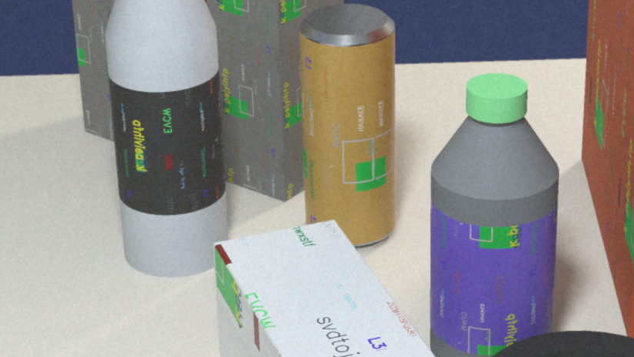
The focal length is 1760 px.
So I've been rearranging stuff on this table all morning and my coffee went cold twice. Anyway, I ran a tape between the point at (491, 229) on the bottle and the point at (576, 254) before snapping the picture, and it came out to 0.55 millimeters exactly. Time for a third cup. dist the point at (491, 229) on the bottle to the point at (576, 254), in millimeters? I think there's been a mix-up: it looks like 165 millimeters, not 0.55 millimeters.
